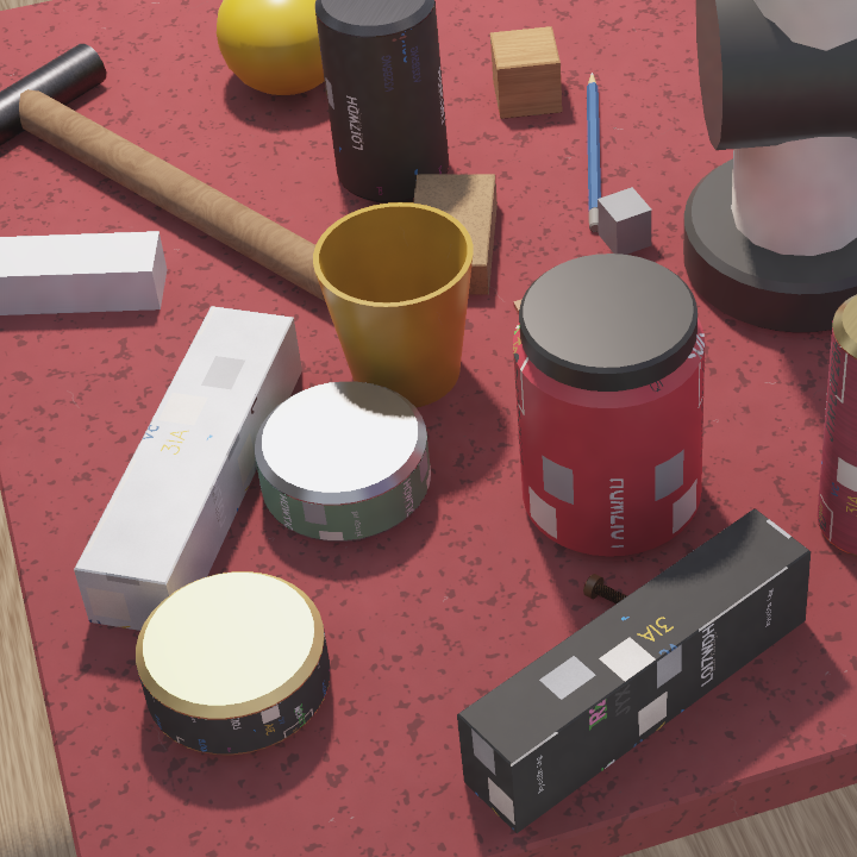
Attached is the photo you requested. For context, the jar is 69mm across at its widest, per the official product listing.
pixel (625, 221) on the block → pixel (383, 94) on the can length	121mm
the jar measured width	69mm
